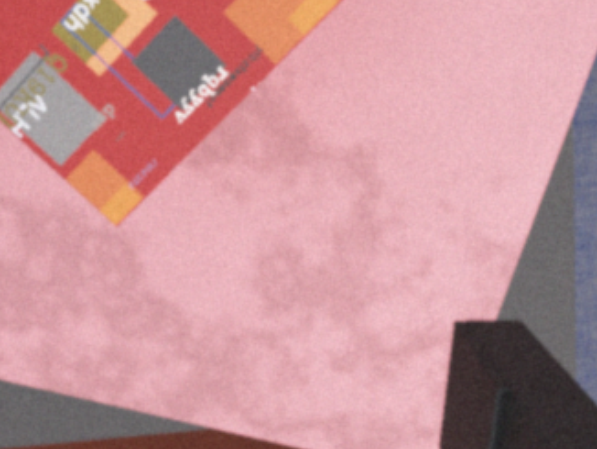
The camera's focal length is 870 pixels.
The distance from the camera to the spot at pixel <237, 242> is 0.428 meters.
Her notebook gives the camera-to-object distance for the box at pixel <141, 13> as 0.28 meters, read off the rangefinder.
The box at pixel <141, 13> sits 0.28 meters from the camera.
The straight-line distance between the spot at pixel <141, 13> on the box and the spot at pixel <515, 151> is 0.192 meters.
